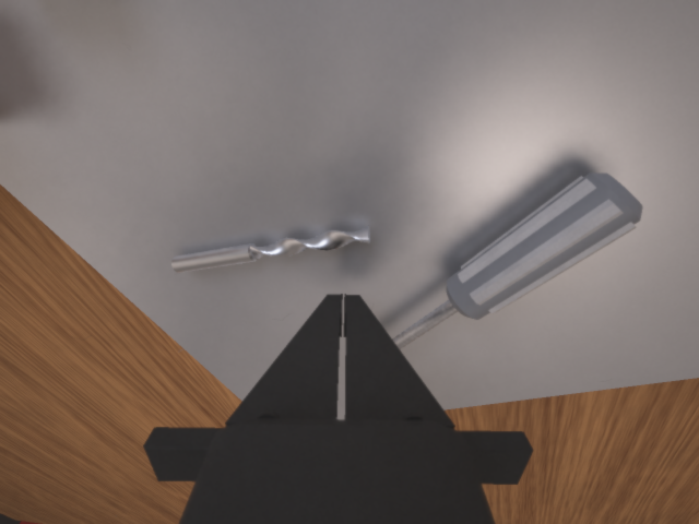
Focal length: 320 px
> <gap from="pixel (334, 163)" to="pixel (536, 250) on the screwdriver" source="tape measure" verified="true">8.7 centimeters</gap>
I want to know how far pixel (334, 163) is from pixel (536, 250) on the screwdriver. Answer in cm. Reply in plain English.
From pixel (536, 250) on the screwdriver to pixel (334, 163) it is 8.7 centimeters.
